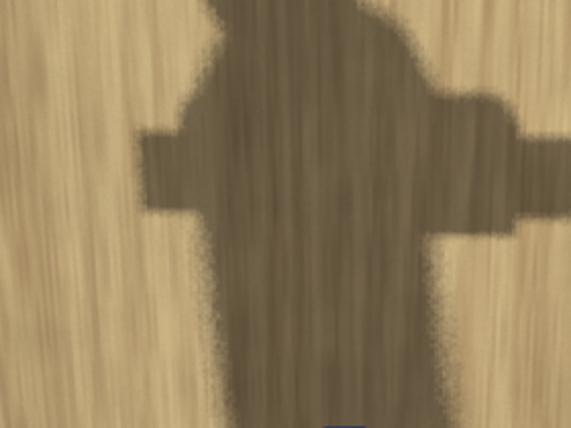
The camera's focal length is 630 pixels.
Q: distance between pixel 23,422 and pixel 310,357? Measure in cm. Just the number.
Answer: 10.7
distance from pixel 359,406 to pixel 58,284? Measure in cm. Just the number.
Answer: 11.2
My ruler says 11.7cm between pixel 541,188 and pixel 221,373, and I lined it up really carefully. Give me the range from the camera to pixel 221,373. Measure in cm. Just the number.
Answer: 20.8
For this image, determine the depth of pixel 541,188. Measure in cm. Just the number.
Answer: 18.3
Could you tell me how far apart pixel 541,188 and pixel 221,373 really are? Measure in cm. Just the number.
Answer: 11.7
